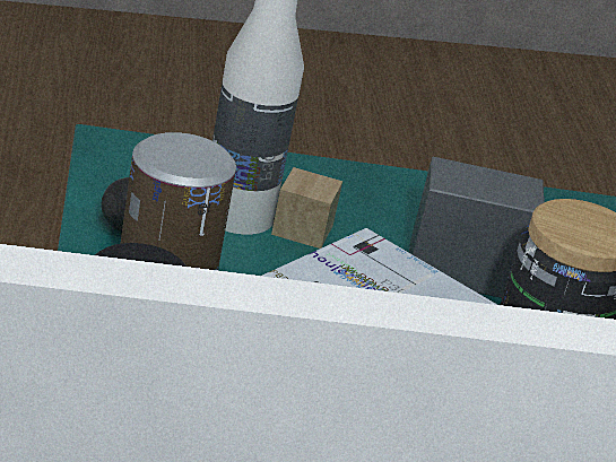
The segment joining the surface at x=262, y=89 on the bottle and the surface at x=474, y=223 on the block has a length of 192 millimetres.
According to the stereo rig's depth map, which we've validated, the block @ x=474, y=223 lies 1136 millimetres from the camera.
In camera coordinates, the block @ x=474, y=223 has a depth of 1136 millimetres.
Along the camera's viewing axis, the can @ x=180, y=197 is 1021 millimetres out.
